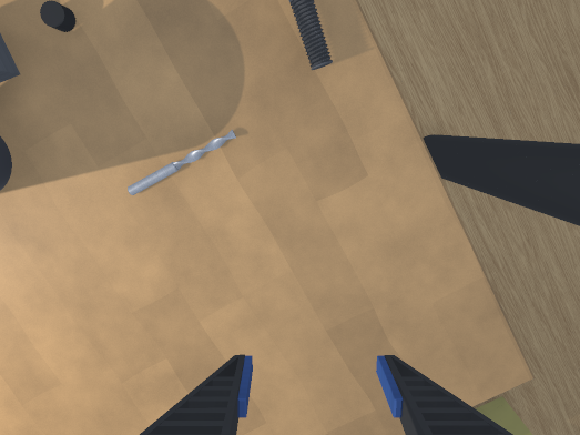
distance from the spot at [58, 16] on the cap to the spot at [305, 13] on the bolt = 161 millimetres
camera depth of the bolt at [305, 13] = 285 millimetres
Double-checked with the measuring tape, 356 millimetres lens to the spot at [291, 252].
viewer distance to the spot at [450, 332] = 371 millimetres
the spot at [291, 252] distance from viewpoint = 356 millimetres
